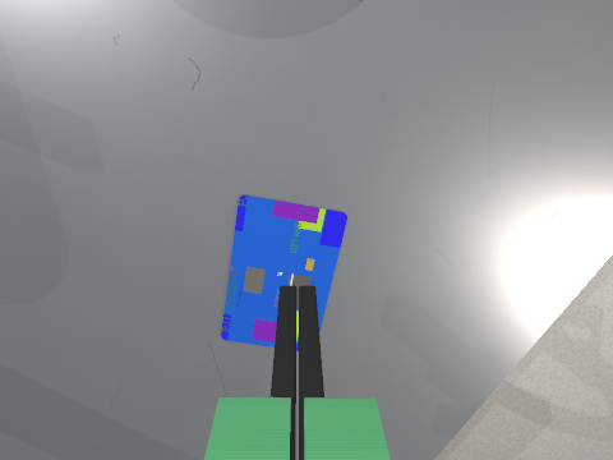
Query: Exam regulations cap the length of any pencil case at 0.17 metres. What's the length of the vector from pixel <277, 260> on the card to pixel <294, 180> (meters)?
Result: 0.042
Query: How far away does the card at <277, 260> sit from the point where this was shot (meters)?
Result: 0.183
